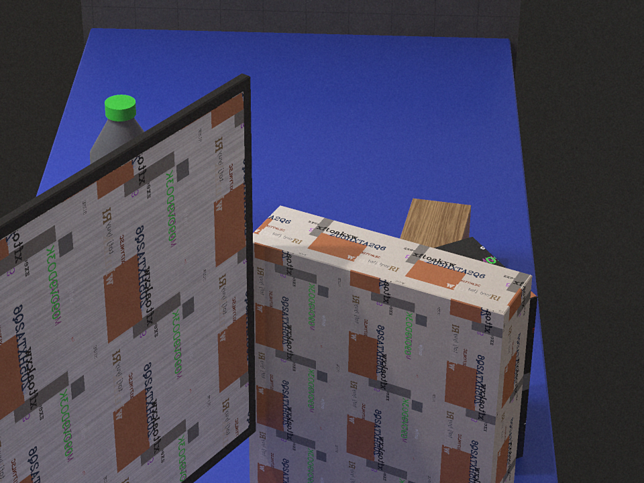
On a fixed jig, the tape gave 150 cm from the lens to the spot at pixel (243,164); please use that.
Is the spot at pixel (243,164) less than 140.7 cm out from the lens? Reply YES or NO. NO.
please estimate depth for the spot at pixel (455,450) 158.2 cm.
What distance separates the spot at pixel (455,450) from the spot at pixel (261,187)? 75.3 cm.
